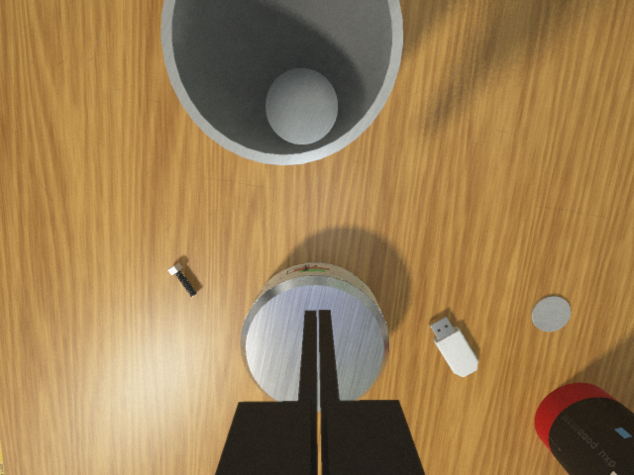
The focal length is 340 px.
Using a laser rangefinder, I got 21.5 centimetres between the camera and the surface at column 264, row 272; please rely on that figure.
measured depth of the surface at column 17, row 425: 24 centimetres
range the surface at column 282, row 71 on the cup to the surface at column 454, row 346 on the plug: 19.7 centimetres
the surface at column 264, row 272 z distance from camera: 21.5 centimetres
